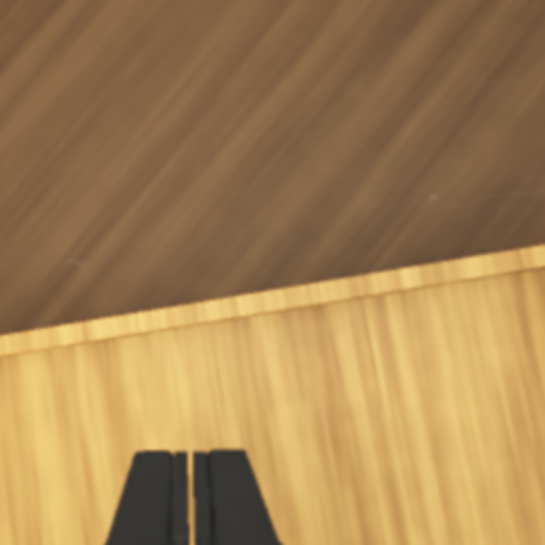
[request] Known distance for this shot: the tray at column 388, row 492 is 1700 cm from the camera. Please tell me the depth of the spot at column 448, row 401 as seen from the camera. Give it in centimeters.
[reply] Approximately 24.3 cm
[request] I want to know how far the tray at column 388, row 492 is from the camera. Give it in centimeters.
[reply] 1700 cm can't be right. It looks like about 24 cm.
